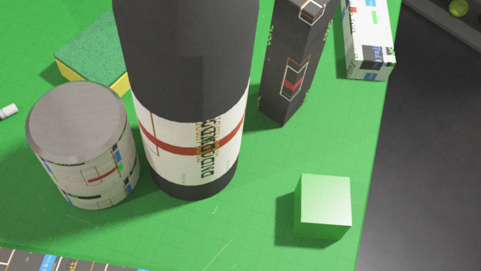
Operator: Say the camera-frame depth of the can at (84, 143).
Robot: The can at (84, 143) is at a depth of 14 inches.
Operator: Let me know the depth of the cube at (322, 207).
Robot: Measured from the camera, the cube at (322, 207) is 17 inches away.
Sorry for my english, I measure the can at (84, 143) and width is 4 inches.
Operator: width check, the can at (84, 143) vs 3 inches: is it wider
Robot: yep
